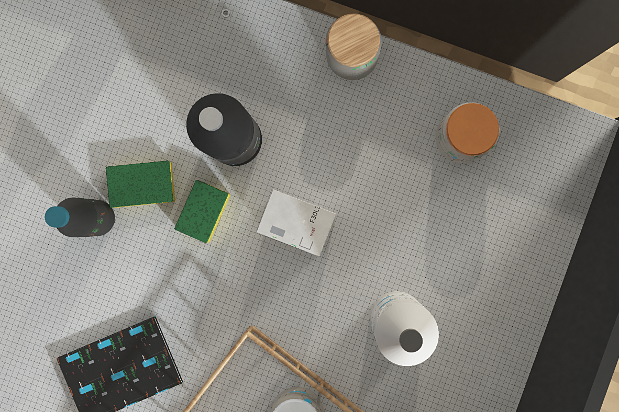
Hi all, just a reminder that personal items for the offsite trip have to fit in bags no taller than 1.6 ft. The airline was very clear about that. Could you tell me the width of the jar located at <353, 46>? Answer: around 0.3 ft
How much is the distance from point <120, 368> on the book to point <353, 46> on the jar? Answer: around 2.1 ft
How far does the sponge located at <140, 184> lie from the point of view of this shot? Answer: around 5.1 ft
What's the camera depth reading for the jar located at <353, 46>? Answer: around 4.8 ft
